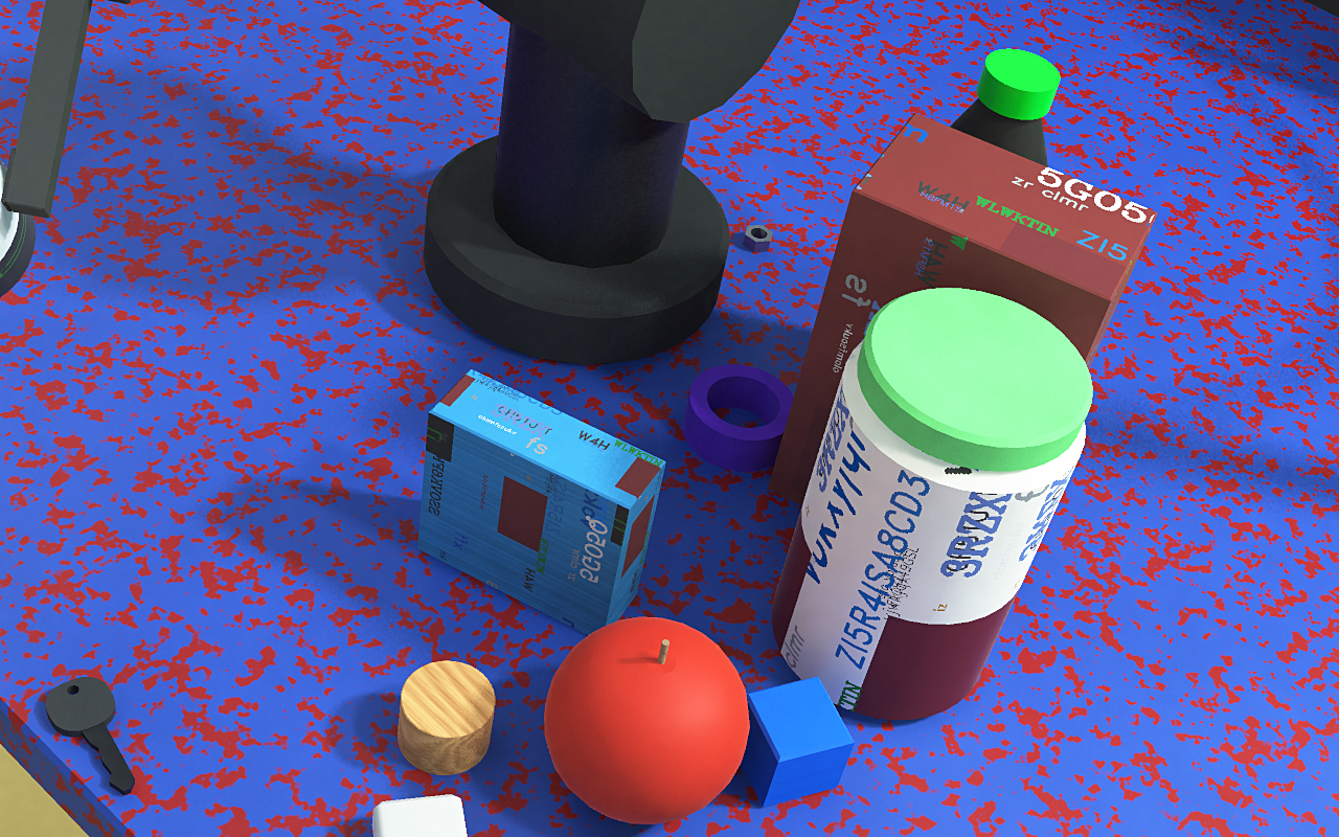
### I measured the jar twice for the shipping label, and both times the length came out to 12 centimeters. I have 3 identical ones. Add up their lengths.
36 centimeters

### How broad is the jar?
roughly 6.1 centimeters

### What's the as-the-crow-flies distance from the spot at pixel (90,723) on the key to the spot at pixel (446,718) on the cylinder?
roughly 9 centimeters

